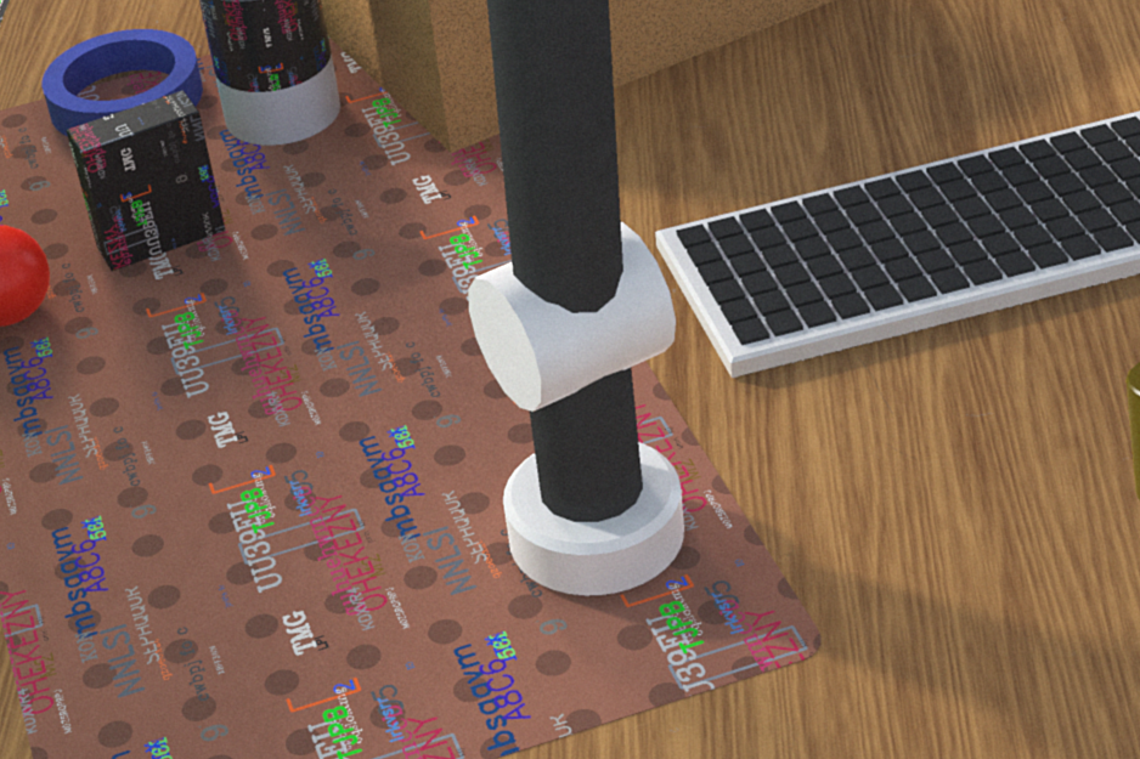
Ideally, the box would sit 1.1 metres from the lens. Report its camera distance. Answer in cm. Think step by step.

Real size ≈ 7.8 cm
Opposite edges: (85, 201), (210, 159)
Size in the image = sqrt((210 - 85)^2 + (201 - 159)^2) = 132 px
Focal length ≈ 2360 px
Depth = focal length * real size / size in the image = 2360 * 7.8 / 132 = 139.5 cm
